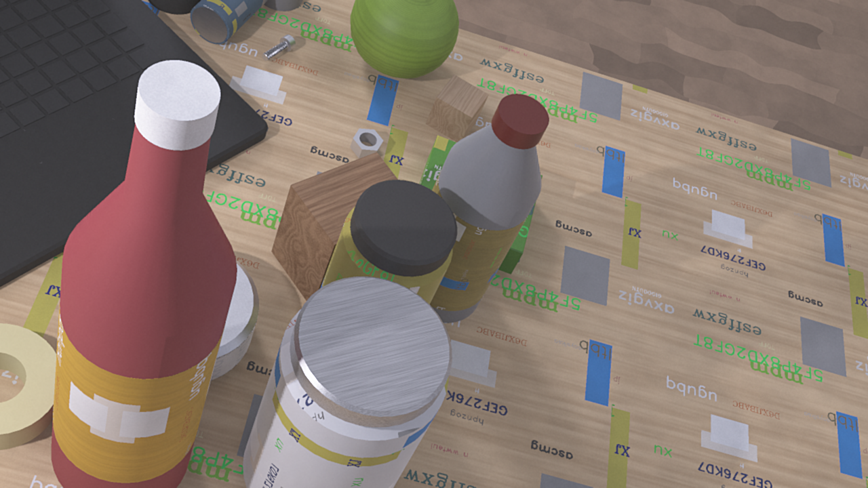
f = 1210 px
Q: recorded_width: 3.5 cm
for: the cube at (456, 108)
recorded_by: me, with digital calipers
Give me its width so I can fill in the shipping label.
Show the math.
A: Physical span ≈ 3.5 cm (your figure)
So the width is 3.5 cm.
